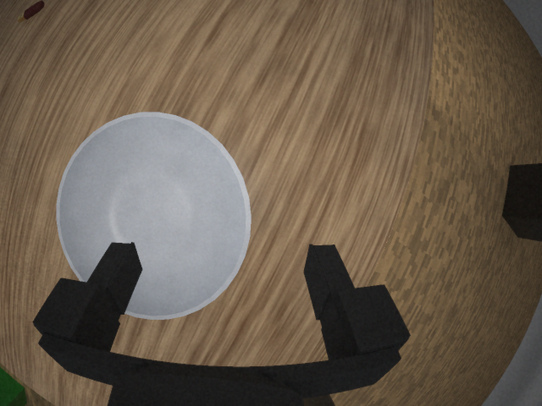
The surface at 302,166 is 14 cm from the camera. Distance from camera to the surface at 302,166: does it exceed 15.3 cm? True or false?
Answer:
false
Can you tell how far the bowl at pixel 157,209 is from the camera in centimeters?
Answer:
approximately 12.3 cm
